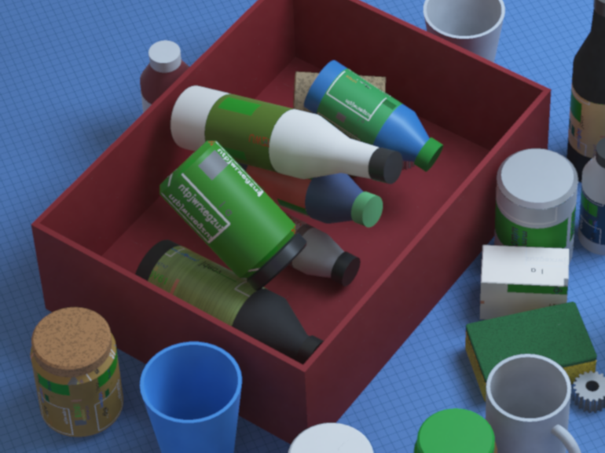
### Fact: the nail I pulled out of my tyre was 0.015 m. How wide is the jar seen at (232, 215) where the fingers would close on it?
0.07 m.

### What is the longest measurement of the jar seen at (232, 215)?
0.13 m.

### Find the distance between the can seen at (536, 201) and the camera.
2.29 m.

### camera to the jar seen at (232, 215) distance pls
2.22 m.

